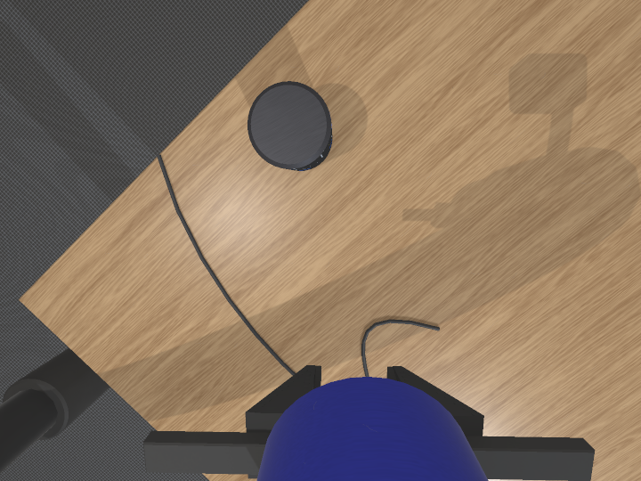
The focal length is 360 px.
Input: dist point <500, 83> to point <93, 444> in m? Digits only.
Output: 1.518
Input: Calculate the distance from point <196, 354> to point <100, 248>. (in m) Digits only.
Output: 0.18
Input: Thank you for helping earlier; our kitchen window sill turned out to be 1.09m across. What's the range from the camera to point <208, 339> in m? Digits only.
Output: 0.469
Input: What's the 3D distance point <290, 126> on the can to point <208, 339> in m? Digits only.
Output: 0.301
